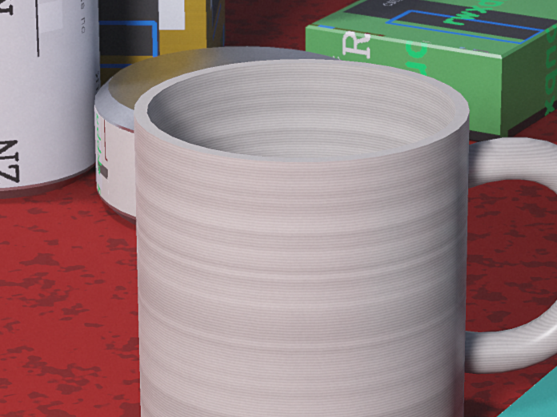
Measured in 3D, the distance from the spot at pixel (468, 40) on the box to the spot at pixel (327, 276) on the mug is 27.6 cm.
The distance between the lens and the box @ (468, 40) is 87.7 cm.
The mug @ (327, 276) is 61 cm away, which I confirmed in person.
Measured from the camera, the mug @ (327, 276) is 61 cm away.
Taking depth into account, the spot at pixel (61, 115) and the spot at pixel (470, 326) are 15.6 cm apart.
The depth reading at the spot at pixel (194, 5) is 87.4 cm.
